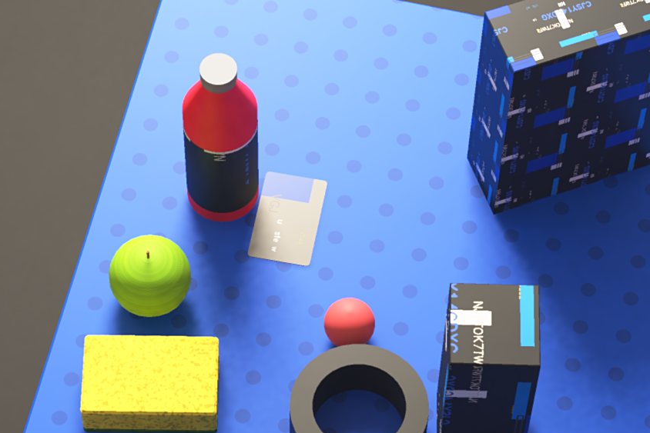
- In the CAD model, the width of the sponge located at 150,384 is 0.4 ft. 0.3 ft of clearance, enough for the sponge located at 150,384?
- No
